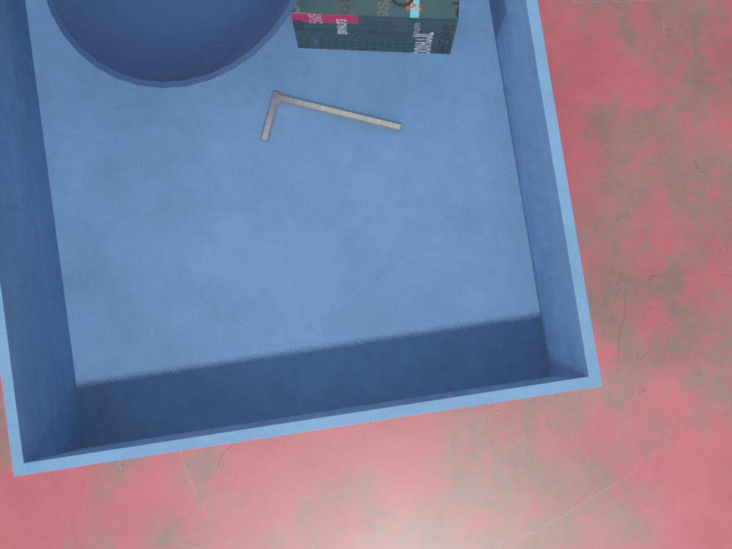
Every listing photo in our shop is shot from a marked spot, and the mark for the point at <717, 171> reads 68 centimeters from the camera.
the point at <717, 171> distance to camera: 68 centimeters.
